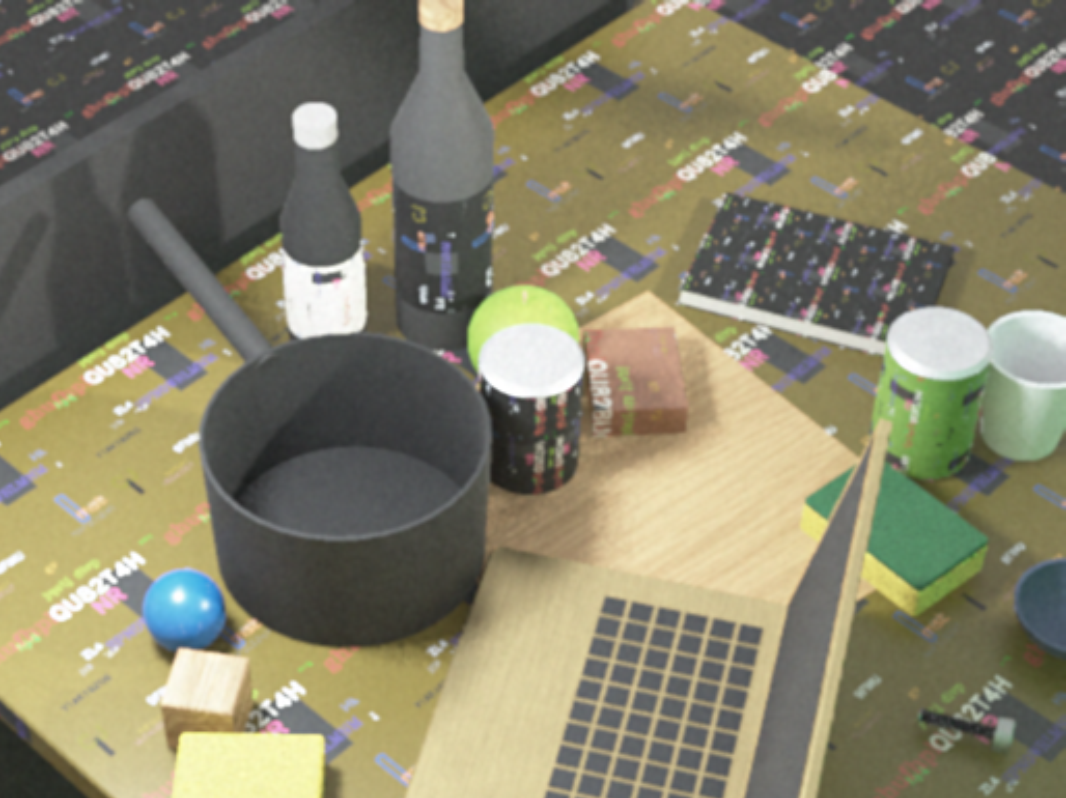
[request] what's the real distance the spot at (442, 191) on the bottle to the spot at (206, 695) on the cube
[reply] 0.42 m
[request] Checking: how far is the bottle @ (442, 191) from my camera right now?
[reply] 1.64 m
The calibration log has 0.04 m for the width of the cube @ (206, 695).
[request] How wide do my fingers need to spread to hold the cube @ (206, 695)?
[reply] 0.04 m
